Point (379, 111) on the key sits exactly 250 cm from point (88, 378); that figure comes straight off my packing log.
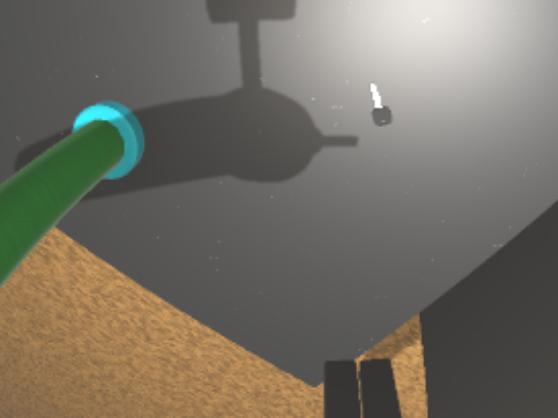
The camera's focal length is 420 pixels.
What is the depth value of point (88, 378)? Around 226 cm
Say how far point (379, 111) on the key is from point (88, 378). 250 cm
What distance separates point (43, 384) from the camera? Around 246.3 cm
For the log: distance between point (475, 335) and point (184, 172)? Around 74.5 cm
